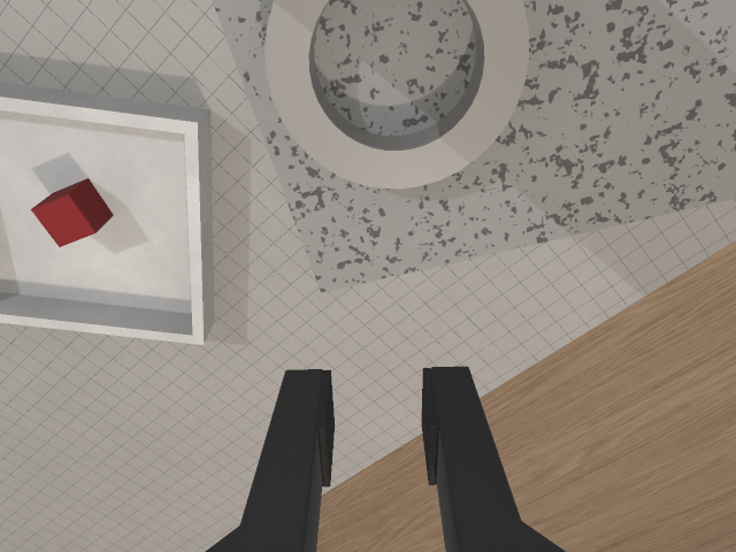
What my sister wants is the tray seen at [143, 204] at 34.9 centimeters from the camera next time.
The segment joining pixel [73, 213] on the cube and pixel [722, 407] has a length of 158.9 centimeters.
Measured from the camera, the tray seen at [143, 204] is 29.8 centimeters away.
